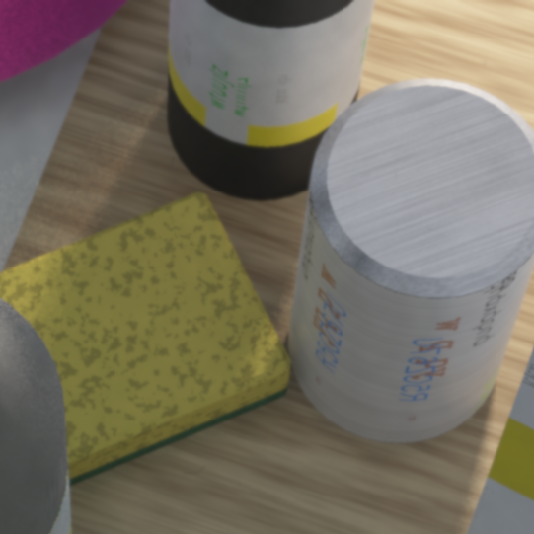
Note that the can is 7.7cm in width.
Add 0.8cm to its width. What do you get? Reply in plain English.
Going by the figure you gave, it's 8.5cm.
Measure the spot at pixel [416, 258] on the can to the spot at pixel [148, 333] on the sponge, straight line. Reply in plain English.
I get 14.9cm.
